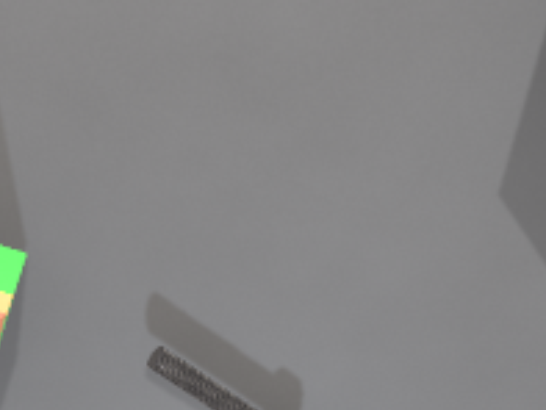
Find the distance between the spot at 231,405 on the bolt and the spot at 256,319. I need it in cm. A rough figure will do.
approximately 2 cm

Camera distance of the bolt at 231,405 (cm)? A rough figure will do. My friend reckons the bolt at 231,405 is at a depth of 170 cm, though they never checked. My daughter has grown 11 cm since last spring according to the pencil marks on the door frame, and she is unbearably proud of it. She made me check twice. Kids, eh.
approximately 17 cm

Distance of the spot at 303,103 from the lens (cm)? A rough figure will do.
approximately 14 cm

